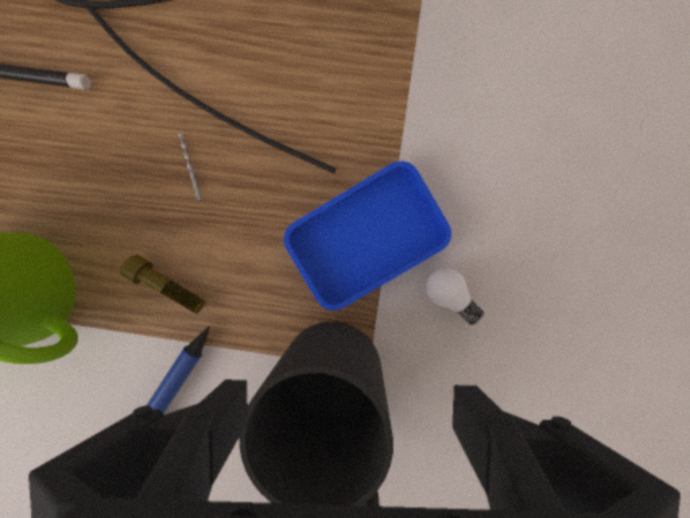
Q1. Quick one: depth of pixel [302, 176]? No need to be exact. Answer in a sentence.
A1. The depth of pixel [302, 176] is 25 cm.

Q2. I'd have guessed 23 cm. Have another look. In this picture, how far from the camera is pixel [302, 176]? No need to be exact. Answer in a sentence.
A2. The camera is separated from pixel [302, 176] by 25 cm.

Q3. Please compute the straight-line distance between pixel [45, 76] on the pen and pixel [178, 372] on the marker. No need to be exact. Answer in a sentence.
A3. The direct distance between pixel [45, 76] on the pen and pixel [178, 372] on the marker works out to 23 cm.

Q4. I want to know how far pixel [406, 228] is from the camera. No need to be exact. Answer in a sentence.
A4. The depth at pixel [406, 228] is 25 cm.

